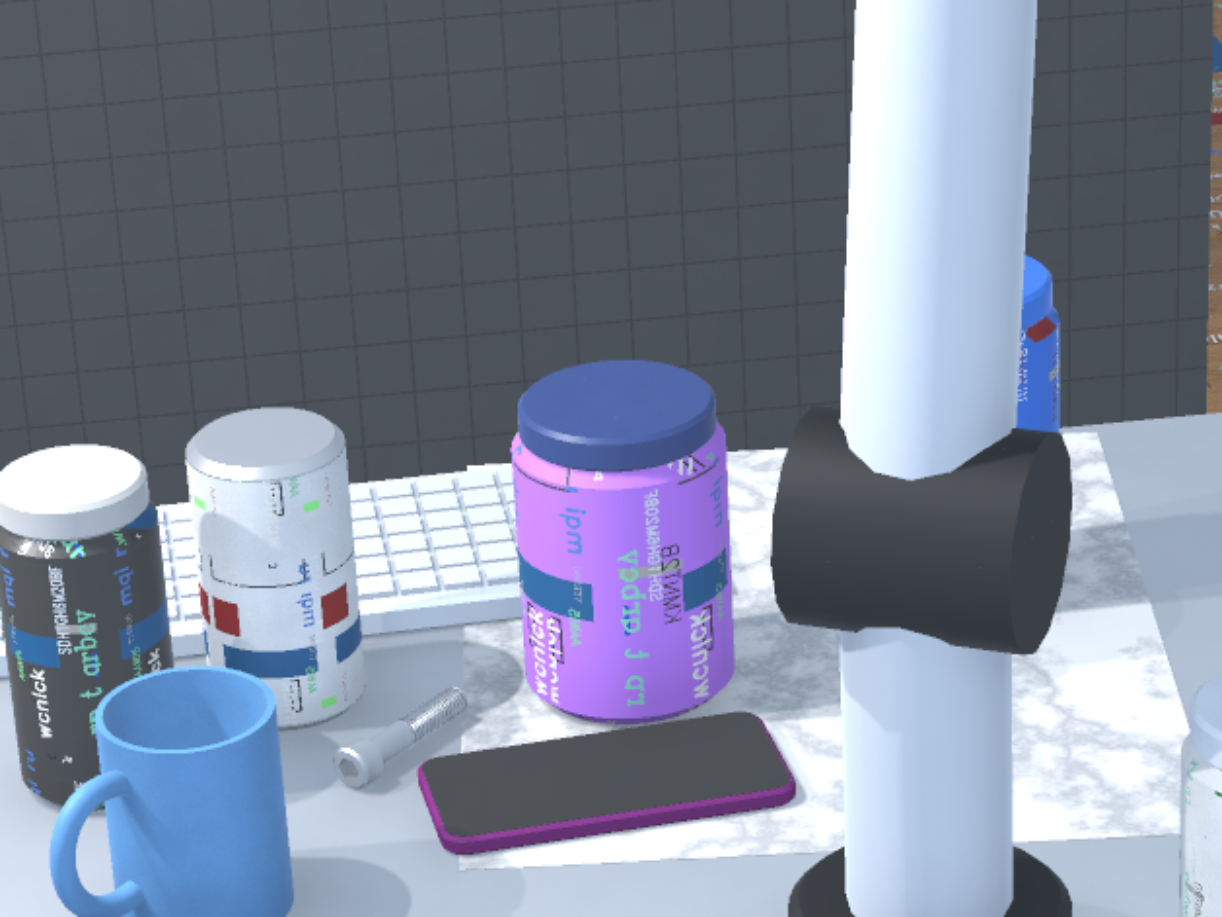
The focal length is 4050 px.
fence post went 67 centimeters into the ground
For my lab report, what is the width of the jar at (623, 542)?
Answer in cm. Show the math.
Depth ≈ 165.8 cm
Edges: (519, 546), (729, 538)
Size in pixels = √((729 − 519)² + (546 − 538)²) = 210 px
Physical size = depth × size in pixels / focal length = 165.8 × 210 / 4050 = 8.6 cm
